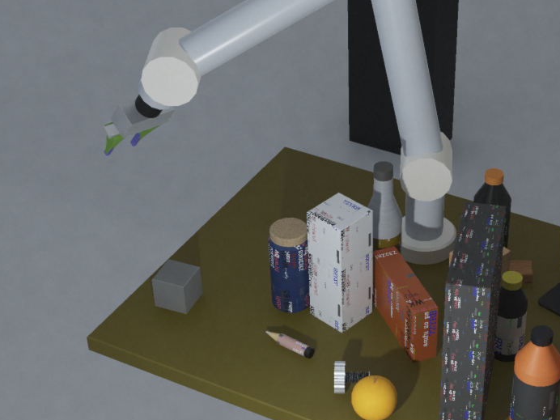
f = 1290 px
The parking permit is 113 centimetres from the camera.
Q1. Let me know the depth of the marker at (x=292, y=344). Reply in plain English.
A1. The distance between the lens and the marker at (x=292, y=344) is 197 centimetres.

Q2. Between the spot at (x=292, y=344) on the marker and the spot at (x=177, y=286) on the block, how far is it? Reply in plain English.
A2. The segment joining the spot at (x=177, y=286) on the block and the spot at (x=292, y=344) on the marker has a length of 21 centimetres.

